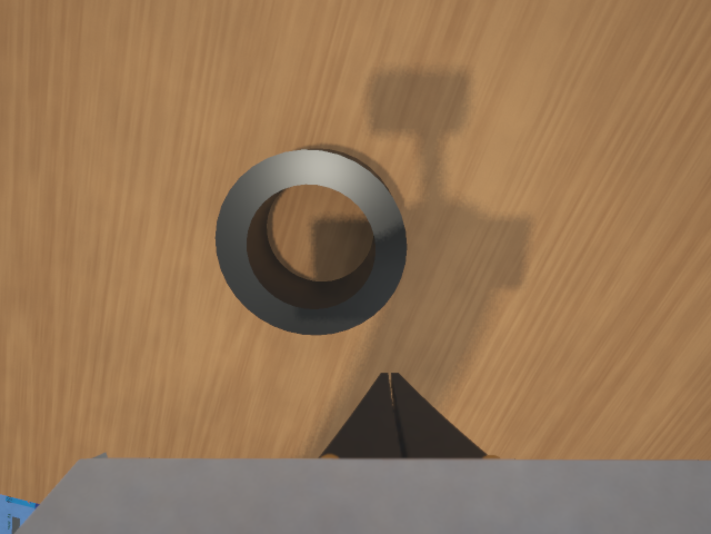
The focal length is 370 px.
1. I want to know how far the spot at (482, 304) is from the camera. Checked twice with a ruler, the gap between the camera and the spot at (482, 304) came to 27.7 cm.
27.7 cm
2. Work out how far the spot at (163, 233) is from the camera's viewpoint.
26.4 cm
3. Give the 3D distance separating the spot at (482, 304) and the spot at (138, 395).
29.2 cm
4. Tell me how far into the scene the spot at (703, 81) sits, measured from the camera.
22.7 cm
